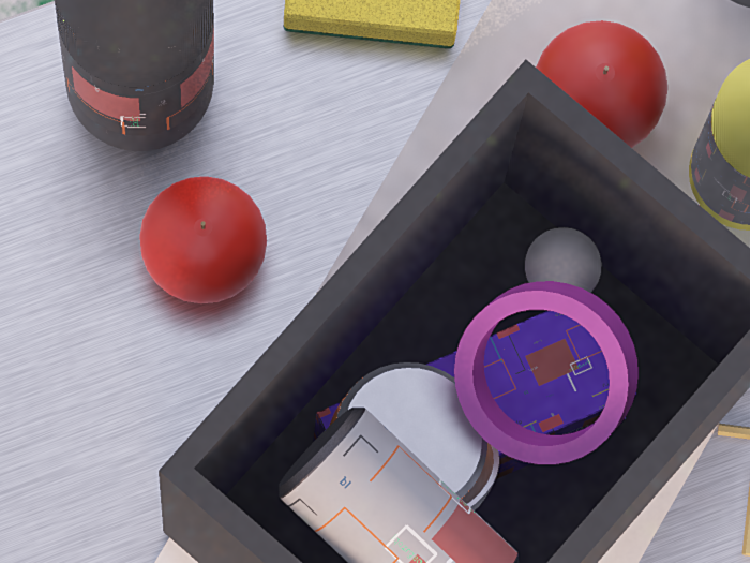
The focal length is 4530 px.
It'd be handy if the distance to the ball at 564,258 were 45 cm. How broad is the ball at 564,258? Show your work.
Distance ~ 253.0 cm
Edges: (528, 252), (600, 263)
Span in pixels = sqrt((600 - 528)**2 + (263 - 252)**2) = 73 px
Actual span = distance * span in pixels / focal length = 253.0 * 73 / 4530 = 4.1 cm
